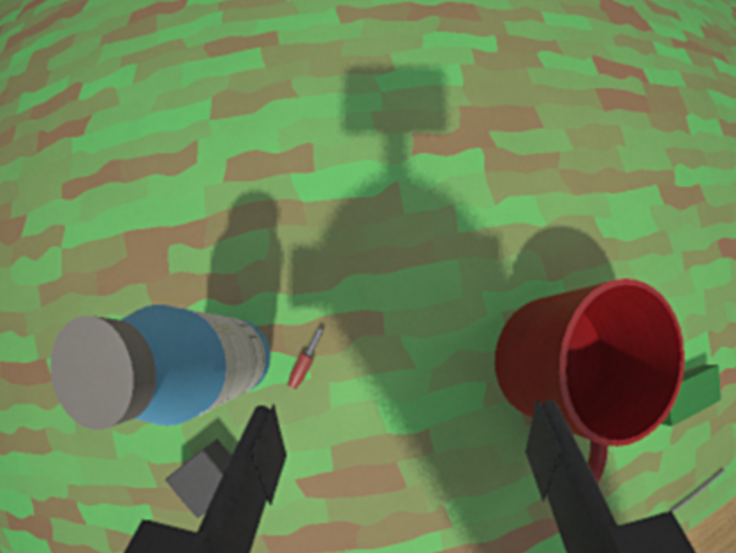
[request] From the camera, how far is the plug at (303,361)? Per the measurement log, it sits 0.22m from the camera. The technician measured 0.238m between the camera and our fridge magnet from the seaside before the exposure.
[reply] 0.22m, as you mentioned.
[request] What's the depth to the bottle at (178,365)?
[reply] Depth: 0.112m.
